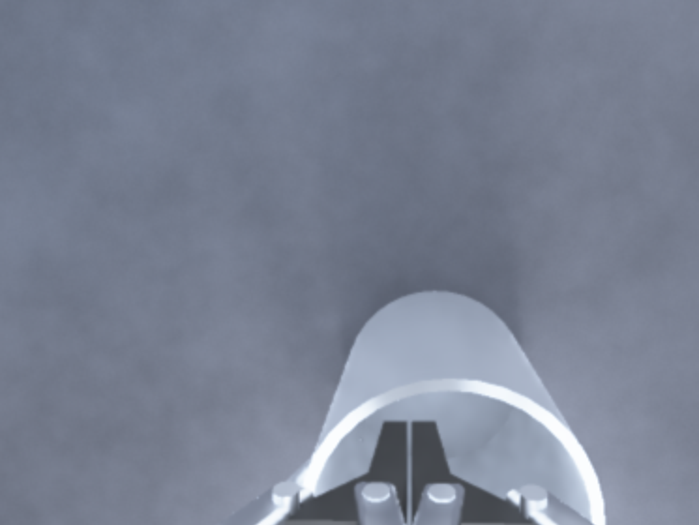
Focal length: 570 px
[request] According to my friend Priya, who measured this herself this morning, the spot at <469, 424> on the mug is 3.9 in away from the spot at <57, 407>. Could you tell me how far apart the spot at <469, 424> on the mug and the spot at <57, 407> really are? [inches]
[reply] 3.9 in
